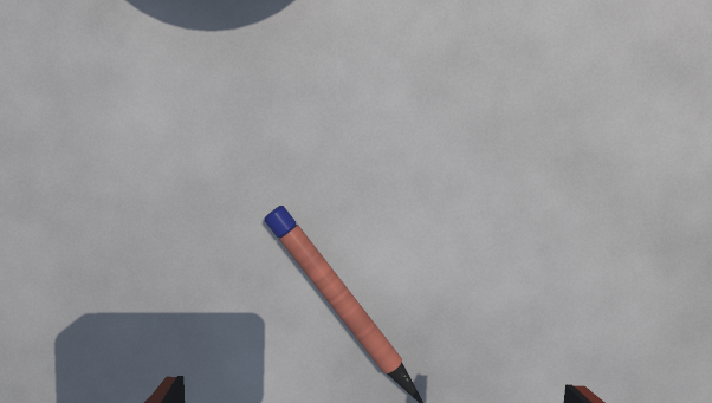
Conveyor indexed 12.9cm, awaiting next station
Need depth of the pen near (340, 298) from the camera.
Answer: about 18.7cm
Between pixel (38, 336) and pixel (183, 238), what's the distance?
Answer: about 7.5cm
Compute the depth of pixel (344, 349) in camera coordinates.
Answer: about 19.9cm
